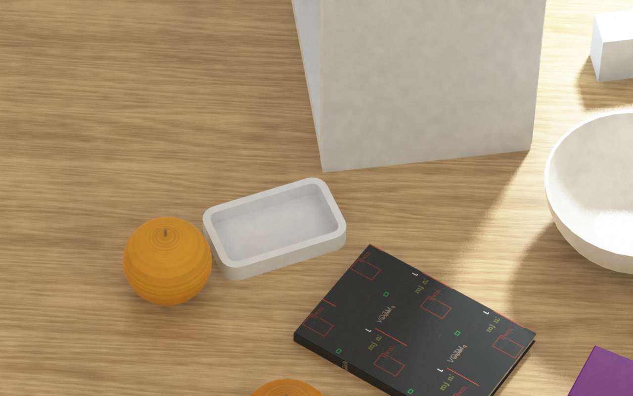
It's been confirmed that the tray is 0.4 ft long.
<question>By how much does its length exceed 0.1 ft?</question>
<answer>0.3 ft</answer>
